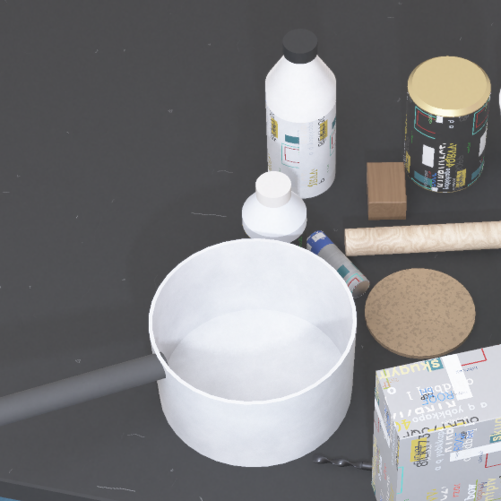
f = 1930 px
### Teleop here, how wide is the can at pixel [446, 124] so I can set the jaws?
Maybe 0.07 m.

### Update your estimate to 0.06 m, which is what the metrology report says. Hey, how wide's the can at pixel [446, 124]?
The stated value is 0.06 m.

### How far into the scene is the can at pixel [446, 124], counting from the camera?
That's 1.42 m.

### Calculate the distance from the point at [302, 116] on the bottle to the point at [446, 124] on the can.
0.11 m

